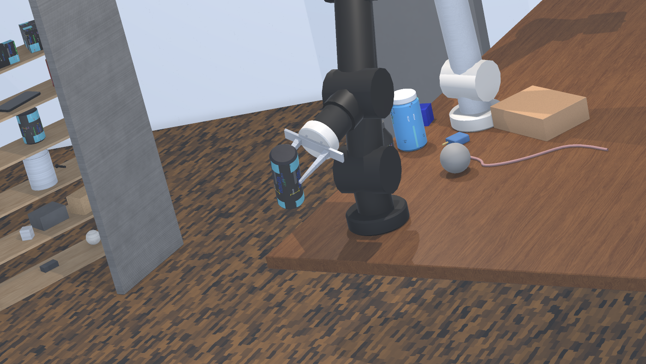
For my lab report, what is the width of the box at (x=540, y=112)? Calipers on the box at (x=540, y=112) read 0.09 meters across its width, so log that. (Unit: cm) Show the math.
Actual size = 9.0 cm (from the question)
Answer: 9.0 cm
